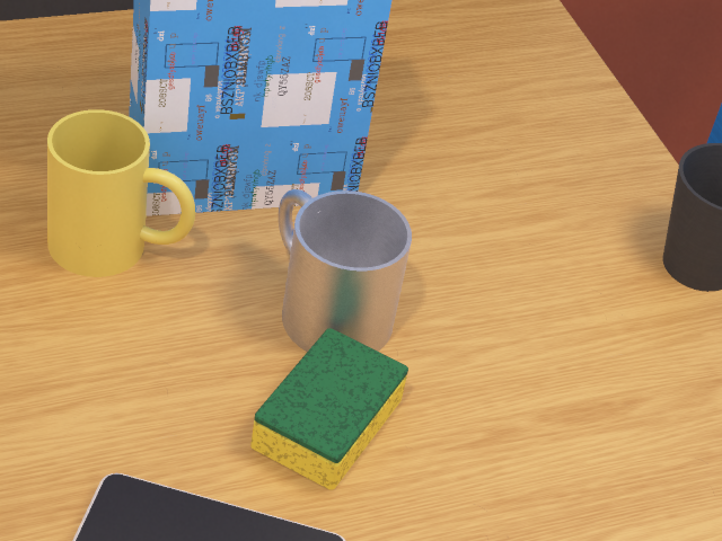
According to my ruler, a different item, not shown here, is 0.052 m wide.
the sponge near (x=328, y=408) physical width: 0.068 m
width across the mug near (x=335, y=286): 0.078 m
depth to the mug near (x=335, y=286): 1.027 m
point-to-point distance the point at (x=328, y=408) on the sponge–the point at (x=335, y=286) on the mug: 0.082 m
